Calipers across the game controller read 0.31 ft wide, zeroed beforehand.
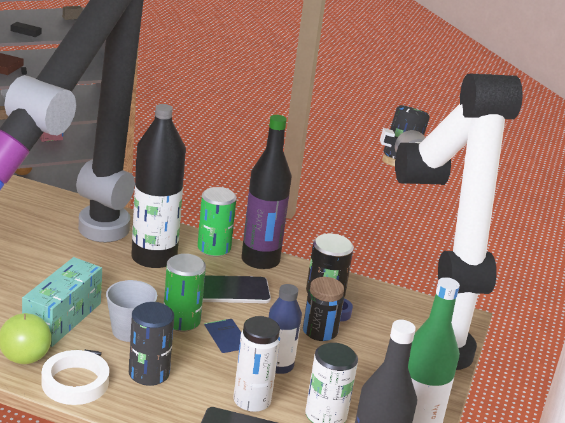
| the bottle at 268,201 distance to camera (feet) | 6 |
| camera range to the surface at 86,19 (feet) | 6 |
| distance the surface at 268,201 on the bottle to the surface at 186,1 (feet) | 13 |
